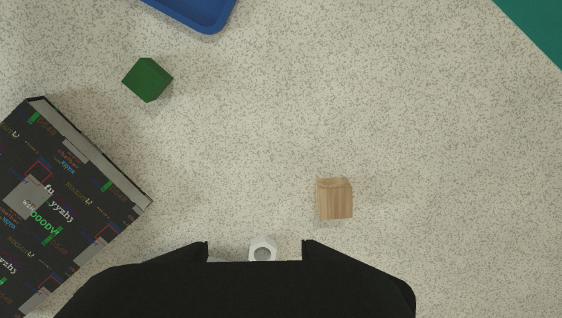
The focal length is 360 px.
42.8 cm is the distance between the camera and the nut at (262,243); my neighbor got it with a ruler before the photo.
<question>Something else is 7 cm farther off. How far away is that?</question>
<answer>49.8 cm.</answer>
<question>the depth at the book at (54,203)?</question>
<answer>Approx. 39.3 cm.</answer>
